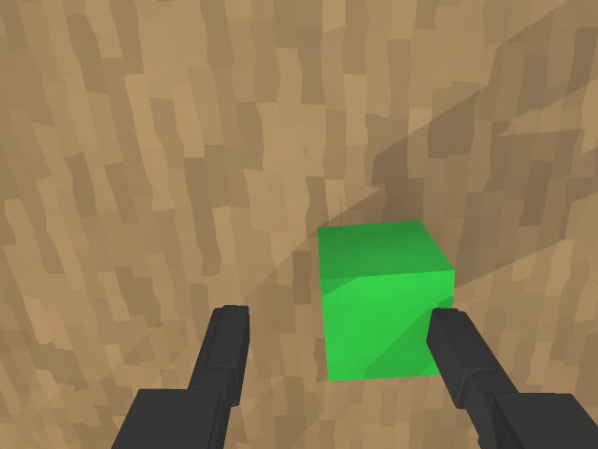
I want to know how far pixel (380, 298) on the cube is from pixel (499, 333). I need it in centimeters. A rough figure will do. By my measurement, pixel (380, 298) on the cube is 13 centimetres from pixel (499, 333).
I'll go with the given 13 centimetres.
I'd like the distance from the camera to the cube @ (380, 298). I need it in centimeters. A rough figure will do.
The camera is 18 centimetres from the cube @ (380, 298).
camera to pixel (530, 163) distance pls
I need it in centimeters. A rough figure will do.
21 centimetres from the camera.
